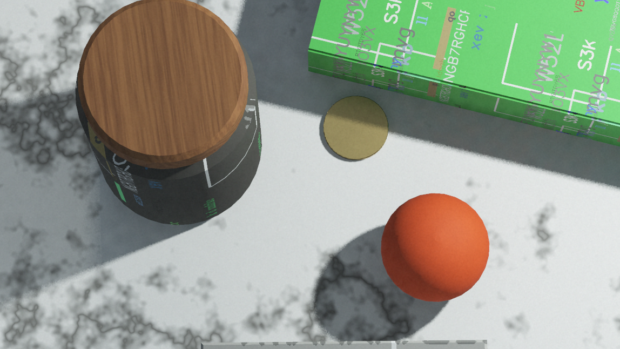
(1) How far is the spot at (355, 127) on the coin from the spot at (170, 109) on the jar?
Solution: 13.2 centimetres
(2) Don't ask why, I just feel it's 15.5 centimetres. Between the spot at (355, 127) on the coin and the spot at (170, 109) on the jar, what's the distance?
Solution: 13.2 centimetres
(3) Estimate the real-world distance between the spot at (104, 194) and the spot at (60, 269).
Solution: 3.3 centimetres
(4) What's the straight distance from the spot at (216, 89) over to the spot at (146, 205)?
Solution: 8.7 centimetres
